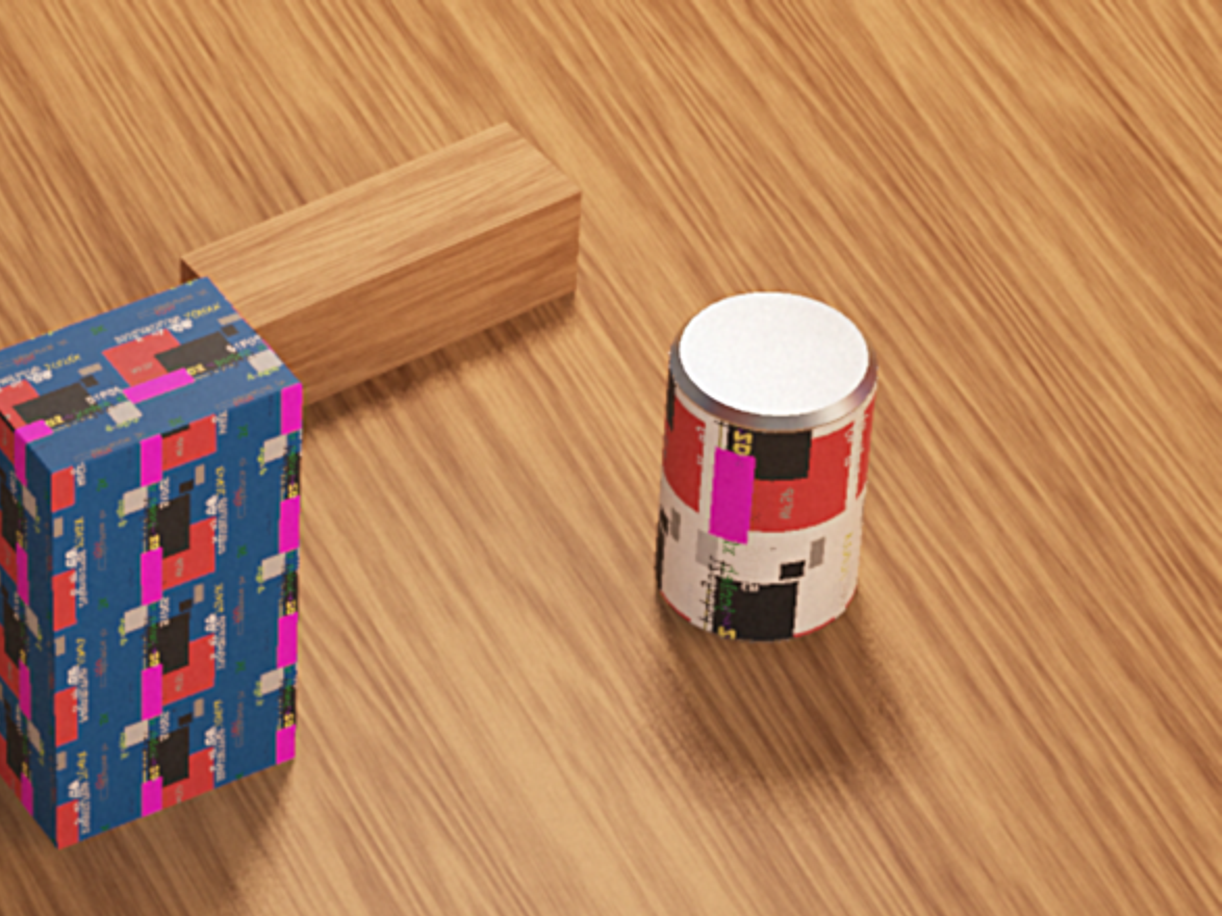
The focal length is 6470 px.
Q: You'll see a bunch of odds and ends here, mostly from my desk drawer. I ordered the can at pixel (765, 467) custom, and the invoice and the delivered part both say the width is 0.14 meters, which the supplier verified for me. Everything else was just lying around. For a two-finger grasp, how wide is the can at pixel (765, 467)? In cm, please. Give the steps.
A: Real span ~ 14.0 cm (your figure)
There's nothing to calculate: the width is 14.0 cm.
